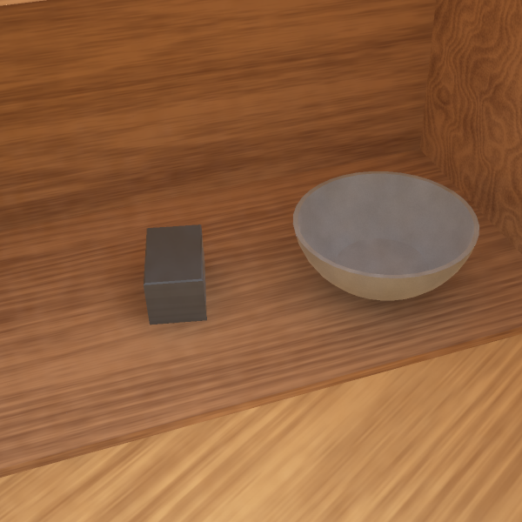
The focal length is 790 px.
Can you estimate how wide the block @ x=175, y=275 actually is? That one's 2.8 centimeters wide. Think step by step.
Actual span = 2.8 cm (as stated)
No estimate is needed, so the answer is 2.8 cm.
